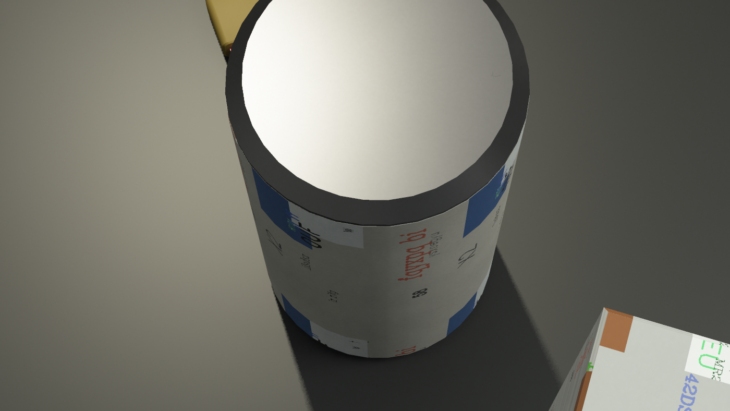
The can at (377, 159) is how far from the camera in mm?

292

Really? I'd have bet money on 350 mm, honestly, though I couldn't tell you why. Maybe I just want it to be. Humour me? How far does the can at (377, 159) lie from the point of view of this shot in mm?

292

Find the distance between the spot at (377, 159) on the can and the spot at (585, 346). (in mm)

71

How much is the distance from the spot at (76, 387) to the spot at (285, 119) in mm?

142

